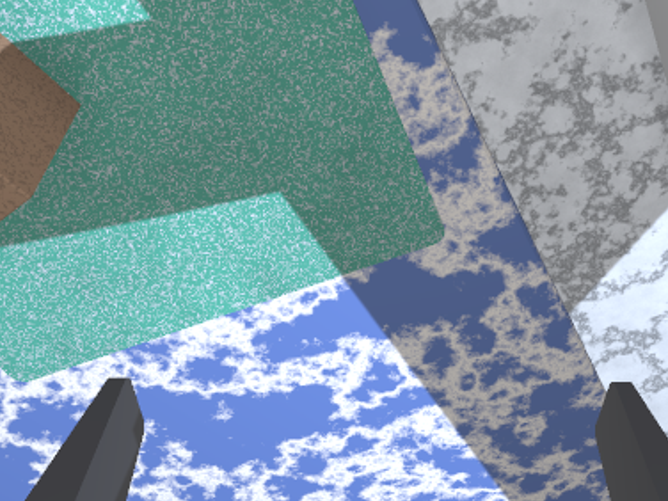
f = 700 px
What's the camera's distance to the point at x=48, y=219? Seen from the camera, the point at x=48, y=219 lies at a depth of 41.2cm.
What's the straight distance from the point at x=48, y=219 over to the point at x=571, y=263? Taking depth into account, the point at x=48, y=219 and the point at x=571, y=263 are 115.6cm apart.
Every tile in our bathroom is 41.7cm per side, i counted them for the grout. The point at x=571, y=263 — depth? The depth of the point at x=571, y=263 is 137.6cm.
